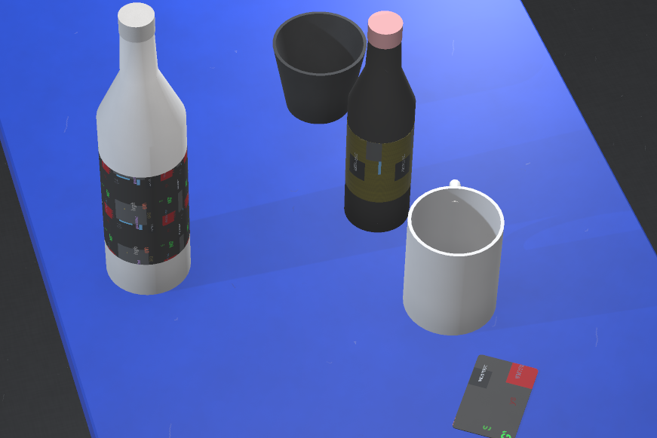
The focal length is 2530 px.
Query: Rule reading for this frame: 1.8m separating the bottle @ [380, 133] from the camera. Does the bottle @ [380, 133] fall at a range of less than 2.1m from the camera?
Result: yes
